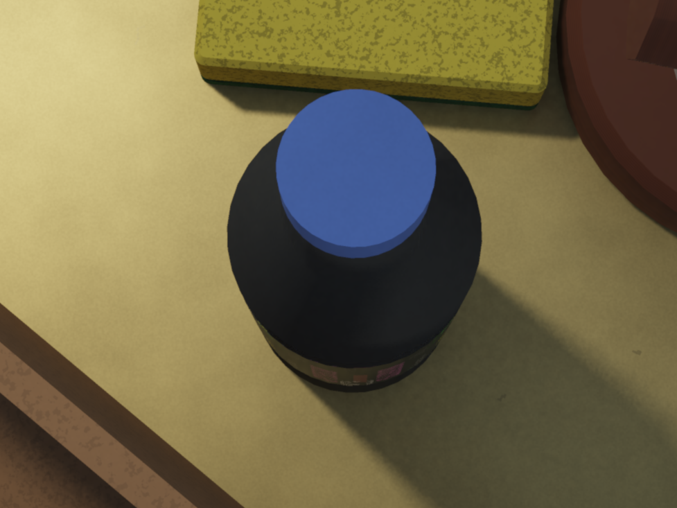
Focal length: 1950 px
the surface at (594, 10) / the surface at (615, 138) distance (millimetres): 38
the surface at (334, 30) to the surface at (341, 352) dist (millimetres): 153
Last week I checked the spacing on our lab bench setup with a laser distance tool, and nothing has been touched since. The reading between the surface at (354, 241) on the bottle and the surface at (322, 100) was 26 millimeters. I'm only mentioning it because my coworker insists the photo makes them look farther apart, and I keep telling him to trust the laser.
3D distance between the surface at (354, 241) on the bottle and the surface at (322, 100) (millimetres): 26
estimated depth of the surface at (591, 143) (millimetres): 553
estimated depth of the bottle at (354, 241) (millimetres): 343
